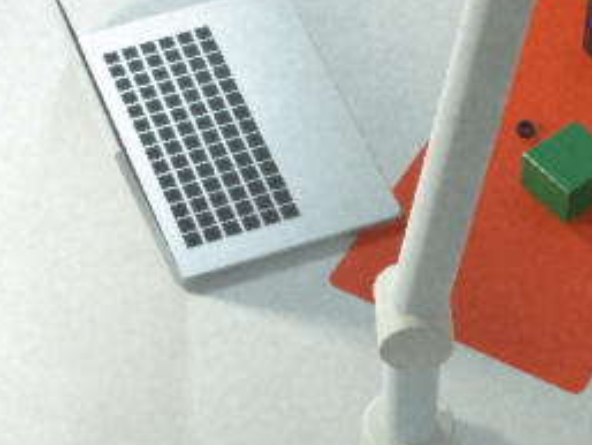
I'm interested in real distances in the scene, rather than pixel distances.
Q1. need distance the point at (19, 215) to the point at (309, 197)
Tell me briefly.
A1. Estimated: 0.9 ft.

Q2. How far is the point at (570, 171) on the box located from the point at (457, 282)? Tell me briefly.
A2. About 0.5 ft.

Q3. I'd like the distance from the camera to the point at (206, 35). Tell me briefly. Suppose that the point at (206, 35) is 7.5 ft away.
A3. The stated value is 7.5 ft.

